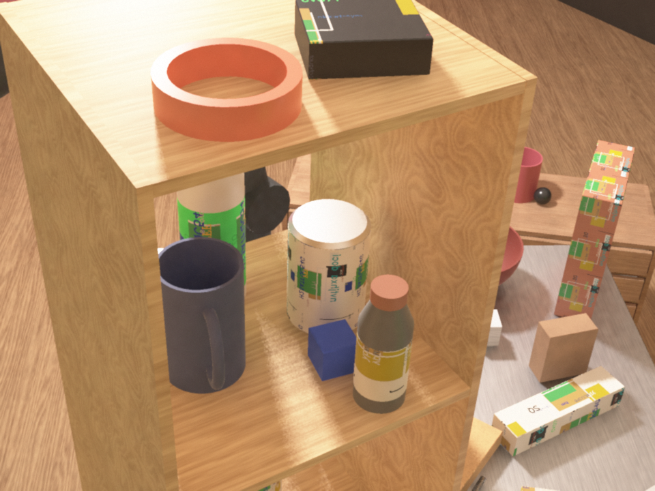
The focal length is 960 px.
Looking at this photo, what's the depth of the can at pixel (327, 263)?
The depth is 83.1 centimetres.

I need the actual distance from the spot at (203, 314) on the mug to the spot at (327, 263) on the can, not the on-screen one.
roughly 12.4 centimetres

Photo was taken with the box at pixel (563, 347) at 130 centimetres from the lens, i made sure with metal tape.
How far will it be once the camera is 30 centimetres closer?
That would be 100 centimetres.

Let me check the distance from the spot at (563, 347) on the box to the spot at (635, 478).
I get 19.4 centimetres.

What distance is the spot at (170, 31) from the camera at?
Depth: 72.6 centimetres.

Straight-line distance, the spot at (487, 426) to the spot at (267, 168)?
I get 214.3 centimetres.

